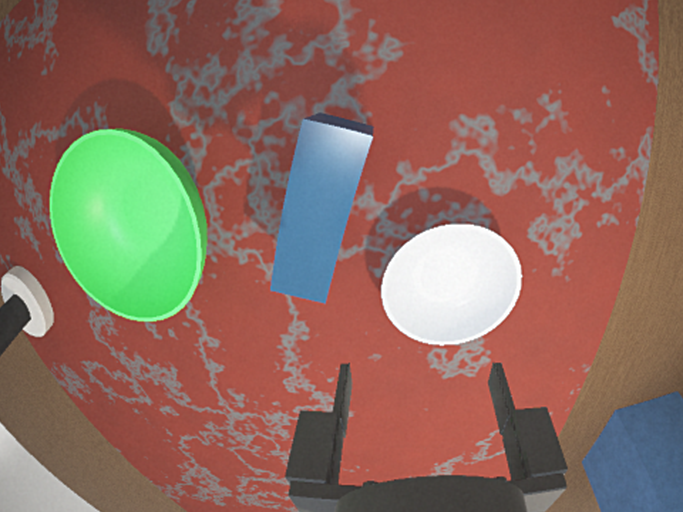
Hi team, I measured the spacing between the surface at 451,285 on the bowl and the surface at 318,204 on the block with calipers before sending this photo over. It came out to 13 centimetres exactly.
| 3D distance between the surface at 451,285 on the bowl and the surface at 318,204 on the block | 13 centimetres |
